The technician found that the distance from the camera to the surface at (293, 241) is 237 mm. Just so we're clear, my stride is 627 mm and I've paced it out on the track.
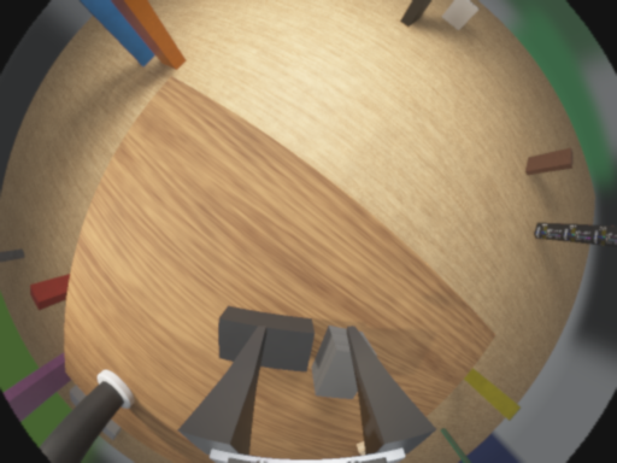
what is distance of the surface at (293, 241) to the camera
237 mm
